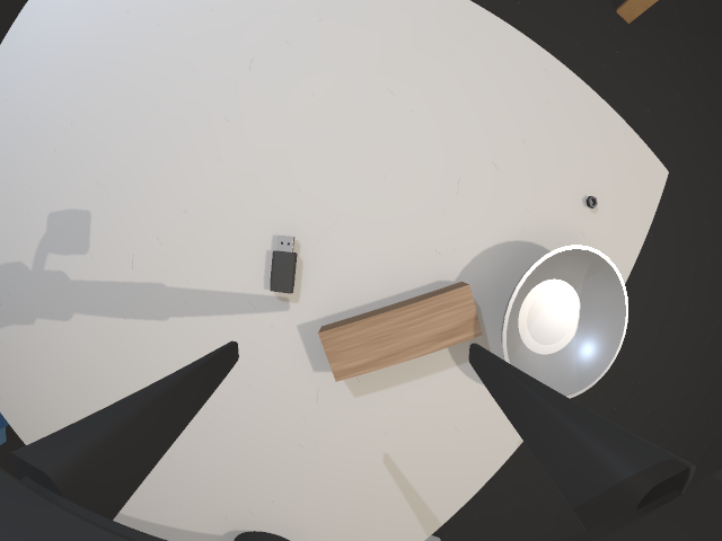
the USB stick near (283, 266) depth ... 247 mm
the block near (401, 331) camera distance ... 238 mm
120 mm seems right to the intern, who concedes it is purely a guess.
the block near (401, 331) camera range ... 238 mm
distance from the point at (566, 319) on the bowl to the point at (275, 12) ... 380 mm
